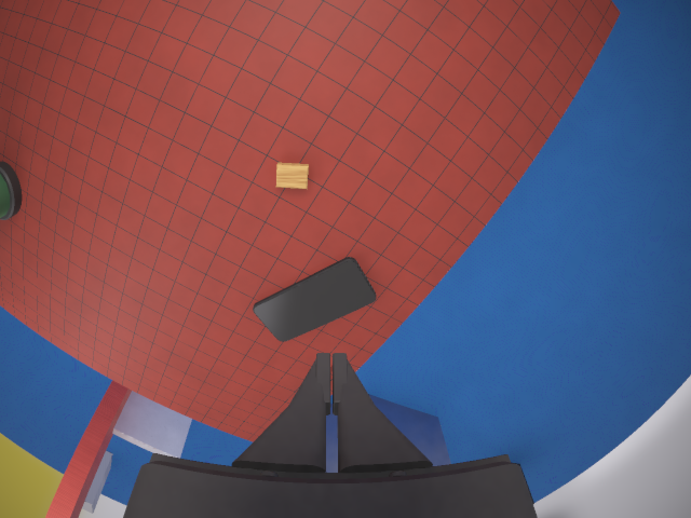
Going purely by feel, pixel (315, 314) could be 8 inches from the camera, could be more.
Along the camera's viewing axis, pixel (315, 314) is 16.4 inches out.
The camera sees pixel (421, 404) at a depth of 60.3 inches.
